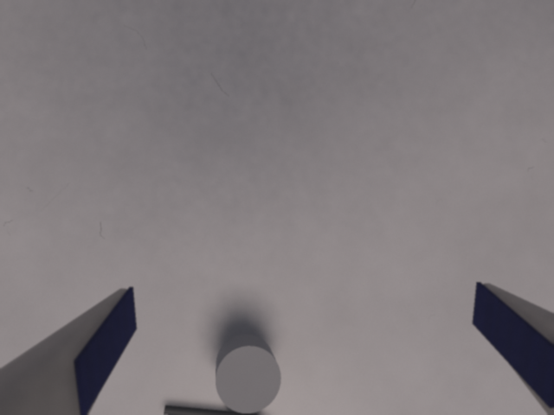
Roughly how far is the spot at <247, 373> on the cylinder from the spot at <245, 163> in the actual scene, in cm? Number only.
12.5
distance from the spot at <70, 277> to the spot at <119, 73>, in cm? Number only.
12.8
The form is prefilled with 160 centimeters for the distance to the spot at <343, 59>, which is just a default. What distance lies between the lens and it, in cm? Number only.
30
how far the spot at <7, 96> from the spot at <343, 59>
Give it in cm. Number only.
21.1
